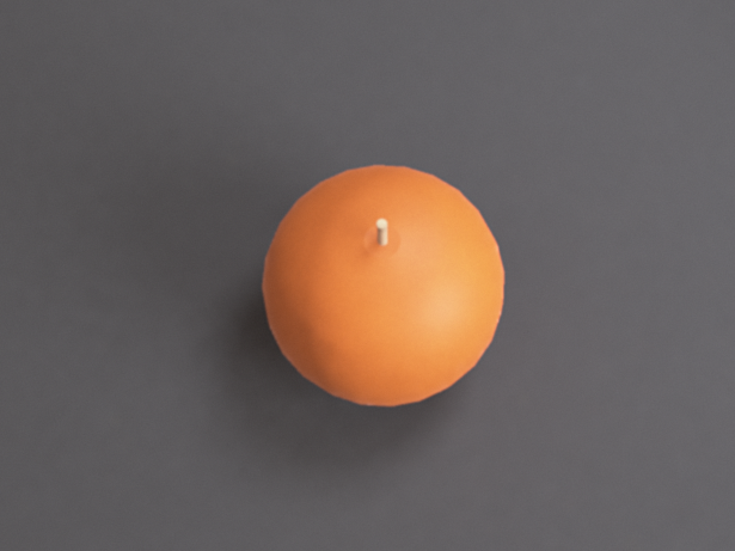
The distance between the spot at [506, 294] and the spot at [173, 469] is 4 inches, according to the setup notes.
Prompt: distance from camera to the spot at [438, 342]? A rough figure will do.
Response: Depth: 14 inches.

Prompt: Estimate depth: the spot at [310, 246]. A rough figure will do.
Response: The depth is 14 inches.

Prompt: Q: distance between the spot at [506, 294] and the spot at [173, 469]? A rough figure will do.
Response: Straight line: 4 inches.

